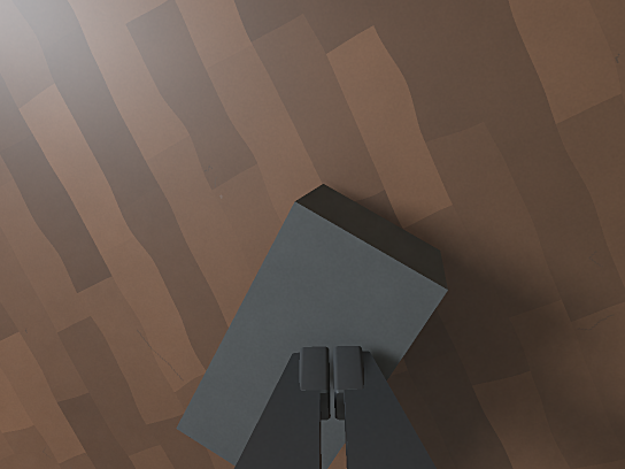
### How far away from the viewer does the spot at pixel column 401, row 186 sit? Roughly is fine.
15 cm

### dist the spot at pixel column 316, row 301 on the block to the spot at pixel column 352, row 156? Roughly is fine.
5 cm

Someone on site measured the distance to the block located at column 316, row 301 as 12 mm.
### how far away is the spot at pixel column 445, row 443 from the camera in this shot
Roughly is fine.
16 cm

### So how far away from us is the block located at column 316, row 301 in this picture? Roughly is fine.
About 12 cm, going by the photo. Is 12 mm a typo?

